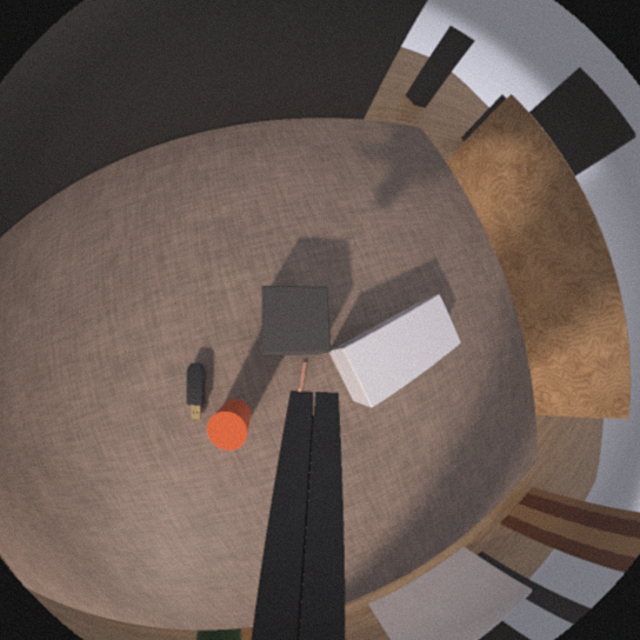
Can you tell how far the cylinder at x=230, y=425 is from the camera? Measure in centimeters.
13.9 centimetres.
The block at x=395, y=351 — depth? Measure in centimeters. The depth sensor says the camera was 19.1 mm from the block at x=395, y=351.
I think there's been a mix-up: it looks like 19.1 centimetres, not 19.1 mm.
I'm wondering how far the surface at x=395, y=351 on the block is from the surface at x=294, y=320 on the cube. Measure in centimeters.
8.5 centimetres.
